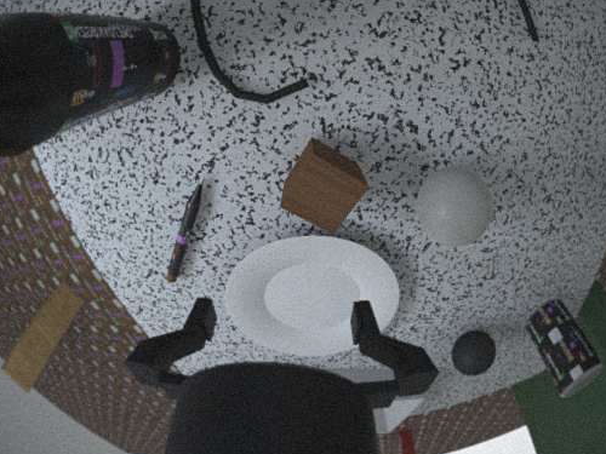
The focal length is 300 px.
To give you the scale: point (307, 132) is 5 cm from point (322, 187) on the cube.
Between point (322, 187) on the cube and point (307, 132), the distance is 5 cm.
